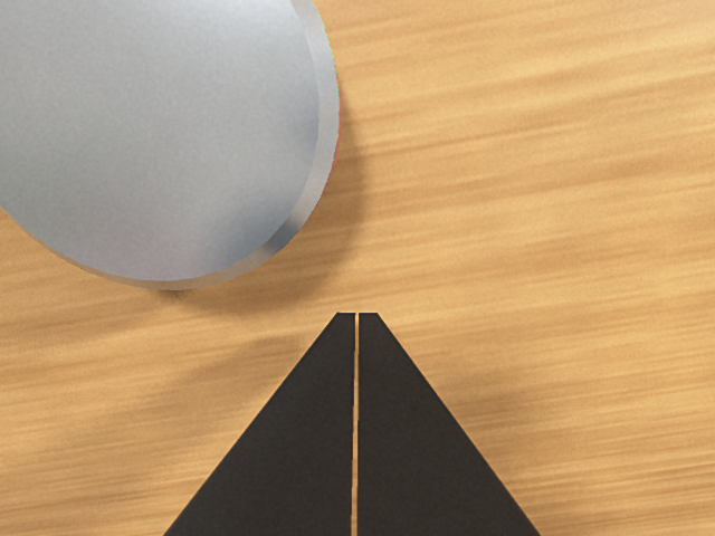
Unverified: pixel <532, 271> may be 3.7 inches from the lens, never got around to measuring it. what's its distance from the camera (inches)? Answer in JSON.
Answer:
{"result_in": 5.2}
